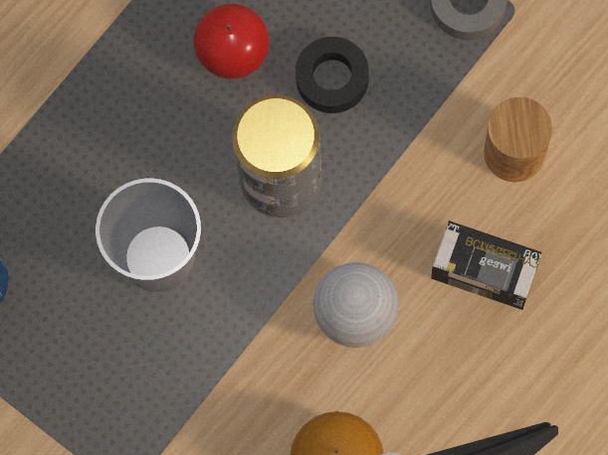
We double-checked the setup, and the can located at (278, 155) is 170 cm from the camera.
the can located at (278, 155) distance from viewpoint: 170 cm
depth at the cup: 180 cm
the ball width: 6 cm
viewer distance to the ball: 173 cm
